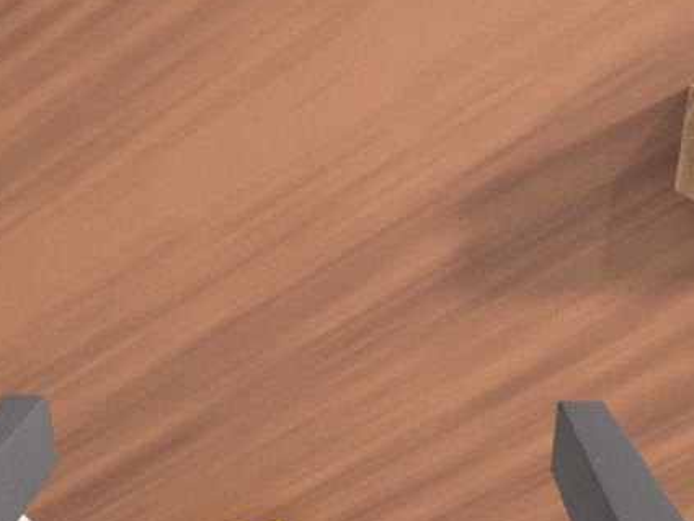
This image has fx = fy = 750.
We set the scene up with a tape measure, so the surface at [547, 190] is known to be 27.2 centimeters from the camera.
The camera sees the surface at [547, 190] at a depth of 27.2 centimeters.
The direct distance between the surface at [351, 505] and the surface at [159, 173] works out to 15.8 centimeters.
